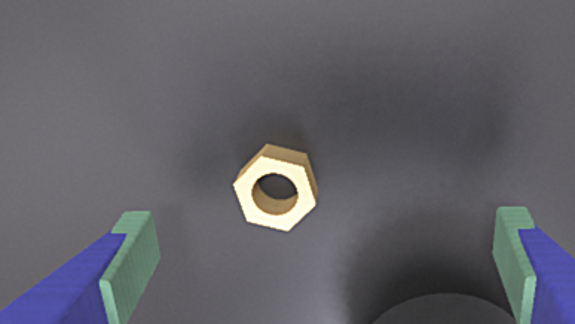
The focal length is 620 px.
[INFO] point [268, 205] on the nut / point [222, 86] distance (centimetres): 3.4
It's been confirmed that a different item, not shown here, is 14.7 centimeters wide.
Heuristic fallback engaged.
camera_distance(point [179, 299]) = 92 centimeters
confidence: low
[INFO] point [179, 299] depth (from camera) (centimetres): 19.4
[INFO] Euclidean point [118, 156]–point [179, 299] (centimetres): 4.8
